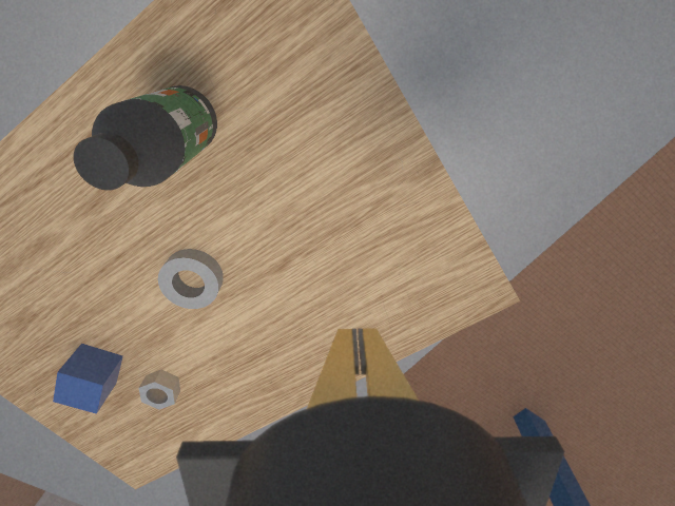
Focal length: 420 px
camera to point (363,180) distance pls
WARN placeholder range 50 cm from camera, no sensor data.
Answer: roughly 38 cm
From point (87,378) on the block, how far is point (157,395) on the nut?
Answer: roughly 8.5 cm
